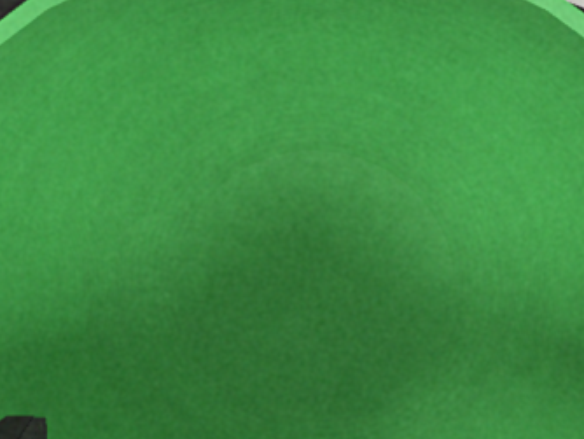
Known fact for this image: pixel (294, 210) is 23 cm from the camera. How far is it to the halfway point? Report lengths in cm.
11.5
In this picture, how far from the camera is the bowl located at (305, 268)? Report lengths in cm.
23.4
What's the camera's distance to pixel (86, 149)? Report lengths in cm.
21.1
